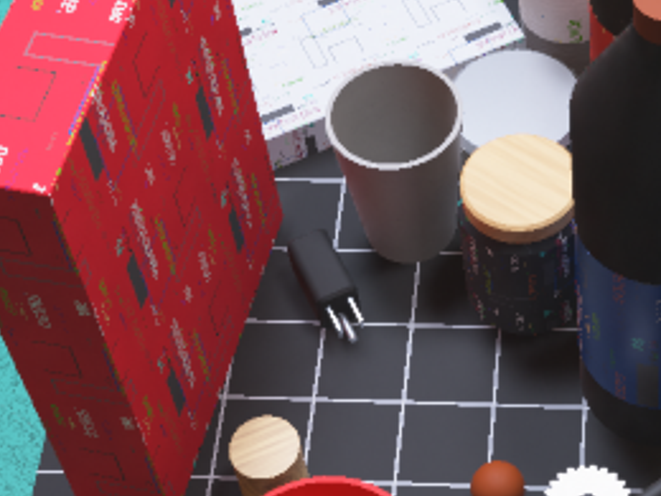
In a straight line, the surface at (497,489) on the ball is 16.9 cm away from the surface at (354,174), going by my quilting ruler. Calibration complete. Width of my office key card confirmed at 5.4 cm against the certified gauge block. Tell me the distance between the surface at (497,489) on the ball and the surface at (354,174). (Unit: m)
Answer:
0.169 metres
